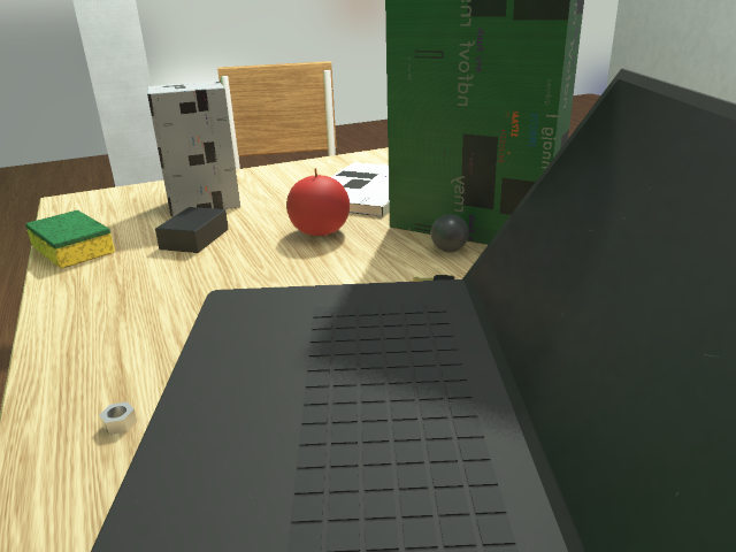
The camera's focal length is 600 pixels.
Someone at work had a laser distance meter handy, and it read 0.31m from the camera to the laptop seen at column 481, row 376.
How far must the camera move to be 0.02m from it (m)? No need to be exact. 0.29m
